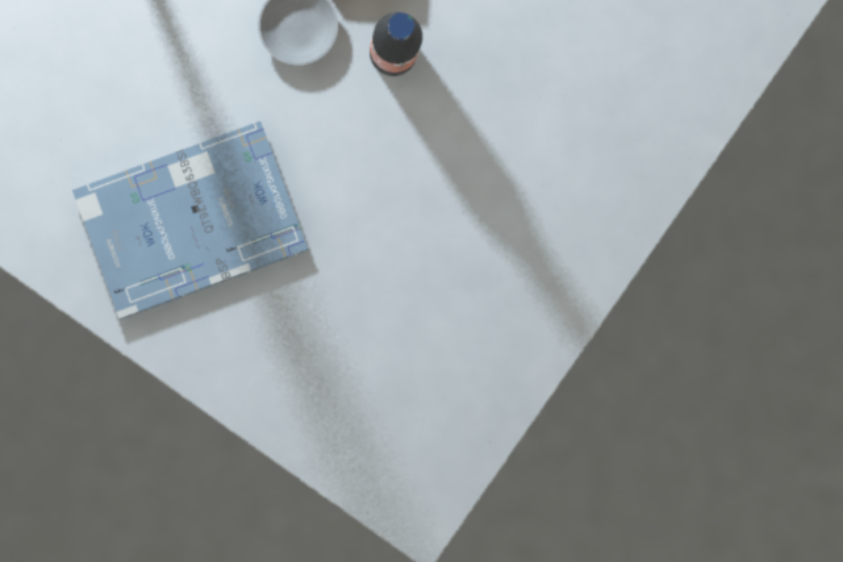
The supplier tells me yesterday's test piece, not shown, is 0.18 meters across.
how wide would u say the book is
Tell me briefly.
0.17 meters, roughly.

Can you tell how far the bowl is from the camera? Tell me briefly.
Estimated at 3.18 meters.

